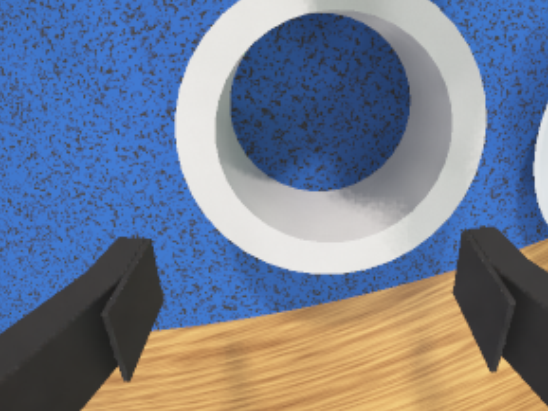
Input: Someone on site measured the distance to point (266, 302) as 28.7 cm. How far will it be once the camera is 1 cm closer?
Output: 27.7 cm
